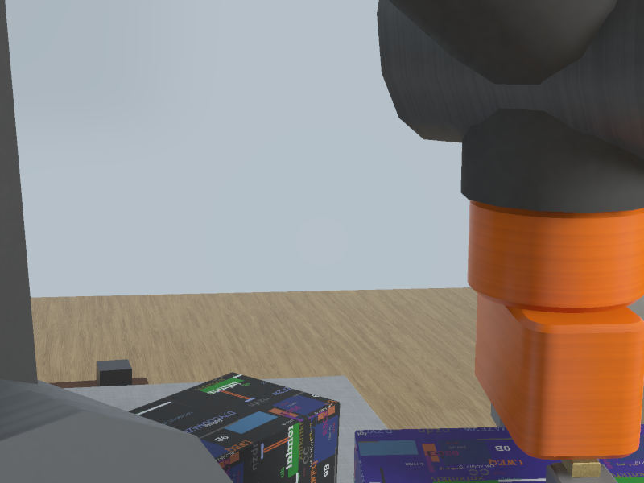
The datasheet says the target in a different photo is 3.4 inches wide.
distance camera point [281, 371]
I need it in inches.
about 150.2 inches
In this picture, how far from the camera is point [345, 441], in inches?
about 28.6 inches
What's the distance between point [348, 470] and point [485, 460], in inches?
about 10.7 inches
